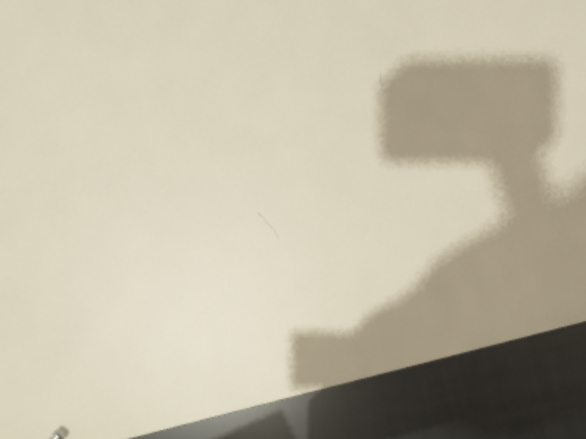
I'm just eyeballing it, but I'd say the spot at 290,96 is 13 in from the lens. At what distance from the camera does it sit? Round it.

Maybe 7 in.

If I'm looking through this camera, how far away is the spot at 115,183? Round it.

Maybe 7 in.

